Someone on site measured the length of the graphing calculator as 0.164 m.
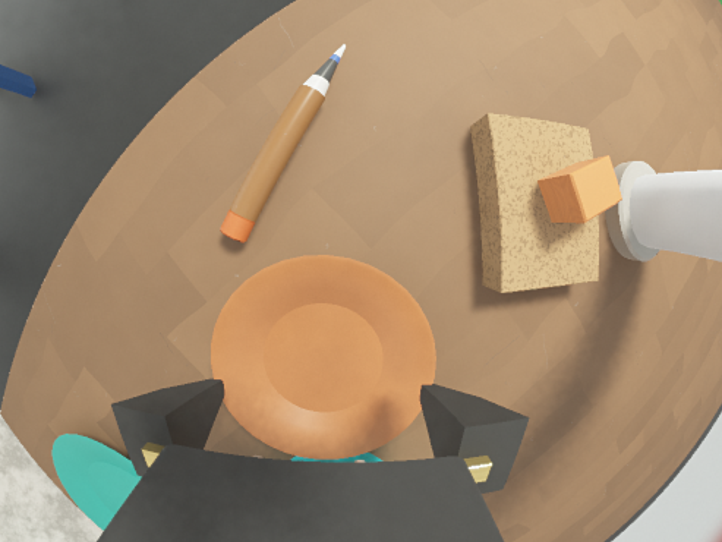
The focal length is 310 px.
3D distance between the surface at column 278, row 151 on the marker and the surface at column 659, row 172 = 0.367 m
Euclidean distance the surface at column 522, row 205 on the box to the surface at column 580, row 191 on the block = 0.041 m
